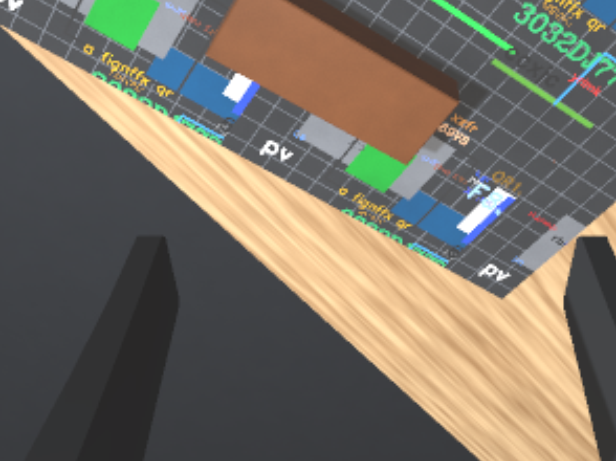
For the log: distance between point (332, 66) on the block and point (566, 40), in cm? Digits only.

12.3

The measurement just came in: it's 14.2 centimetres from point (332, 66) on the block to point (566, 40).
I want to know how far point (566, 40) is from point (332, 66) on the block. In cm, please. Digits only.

14.2

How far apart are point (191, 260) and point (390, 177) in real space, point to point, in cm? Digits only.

150.5

